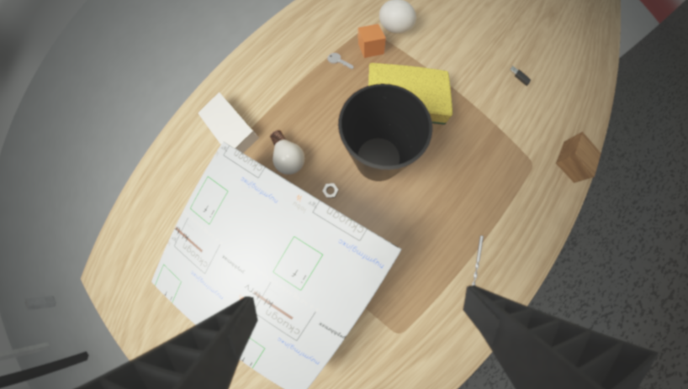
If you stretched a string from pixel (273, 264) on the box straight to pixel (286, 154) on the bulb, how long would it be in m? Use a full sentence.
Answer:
The segment joining pixel (273, 264) on the box and pixel (286, 154) on the bulb has a length of 0.127 m.
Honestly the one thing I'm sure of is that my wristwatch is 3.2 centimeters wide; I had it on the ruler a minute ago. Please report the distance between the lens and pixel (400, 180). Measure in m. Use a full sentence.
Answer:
Along the camera's viewing axis, pixel (400, 180) is 0.32 m out.
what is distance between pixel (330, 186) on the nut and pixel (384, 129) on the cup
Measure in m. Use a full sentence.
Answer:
The direct distance between pixel (330, 186) on the nut and pixel (384, 129) on the cup works out to 0.094 m.
